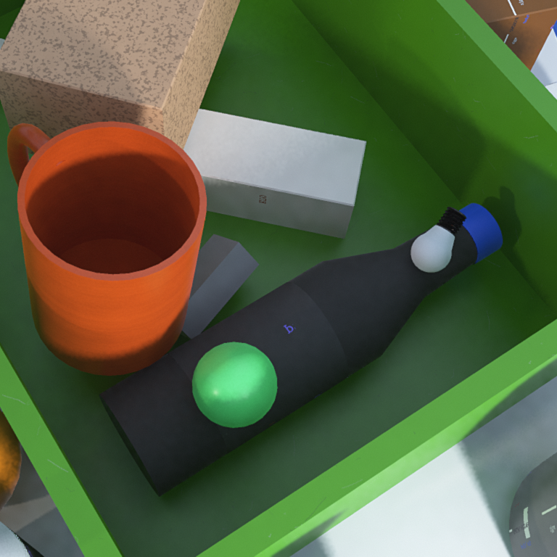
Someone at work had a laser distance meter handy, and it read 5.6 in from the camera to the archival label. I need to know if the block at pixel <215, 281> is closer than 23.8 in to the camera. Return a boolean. true
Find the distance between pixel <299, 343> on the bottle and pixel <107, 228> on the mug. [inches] 4.6 in
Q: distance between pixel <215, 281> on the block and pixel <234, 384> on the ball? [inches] 3.9 in
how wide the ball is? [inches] 1.5 in
